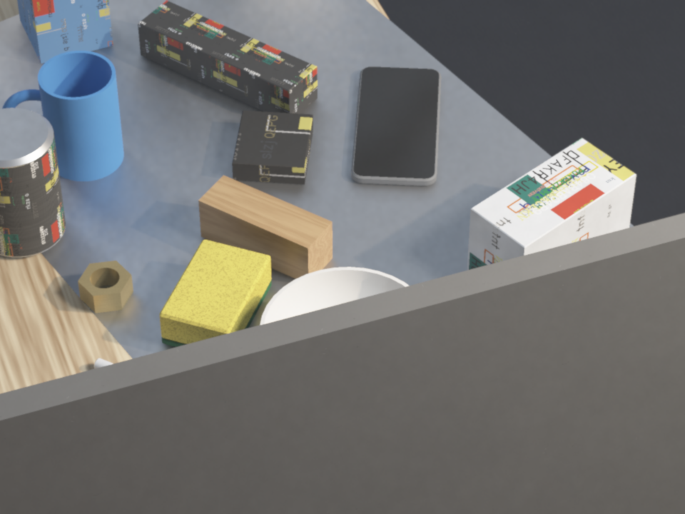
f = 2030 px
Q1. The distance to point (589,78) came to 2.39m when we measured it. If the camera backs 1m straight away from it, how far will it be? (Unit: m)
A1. 3.39m

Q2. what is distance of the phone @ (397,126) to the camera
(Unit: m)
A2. Approximately 1.51m

